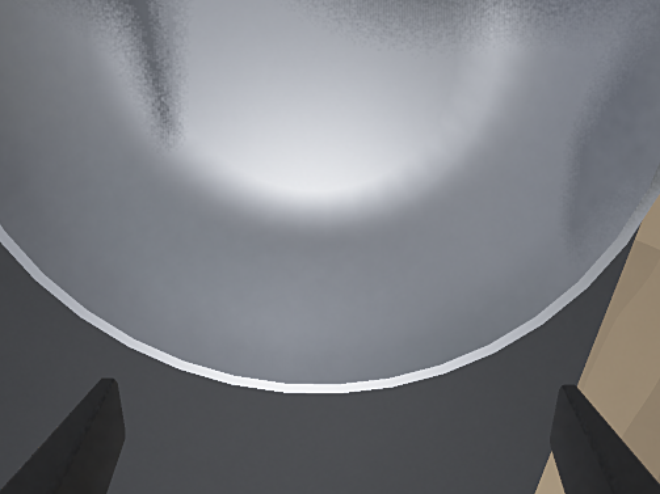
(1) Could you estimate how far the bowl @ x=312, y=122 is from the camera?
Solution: 0.181 metres
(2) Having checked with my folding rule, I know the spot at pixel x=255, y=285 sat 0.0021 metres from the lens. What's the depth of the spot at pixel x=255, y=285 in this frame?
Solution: About 0.196 metres, going by the photo. Is 0.0021 metres a typo?
